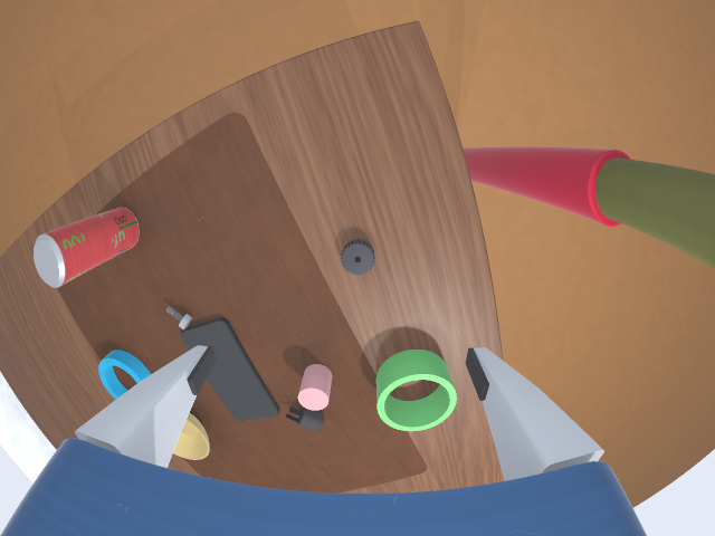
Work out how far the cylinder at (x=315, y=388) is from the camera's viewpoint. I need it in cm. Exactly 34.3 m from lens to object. Roughly 34.3cm. The 34.3 m figure must have the wrong number or unit.
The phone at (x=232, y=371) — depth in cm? 38.4cm
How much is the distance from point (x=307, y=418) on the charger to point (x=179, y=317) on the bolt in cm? 20.6cm
